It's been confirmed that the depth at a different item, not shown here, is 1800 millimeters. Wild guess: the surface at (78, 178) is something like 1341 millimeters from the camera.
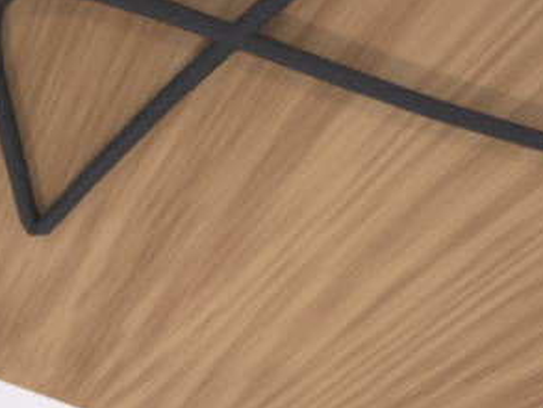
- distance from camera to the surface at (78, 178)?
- 157 millimeters
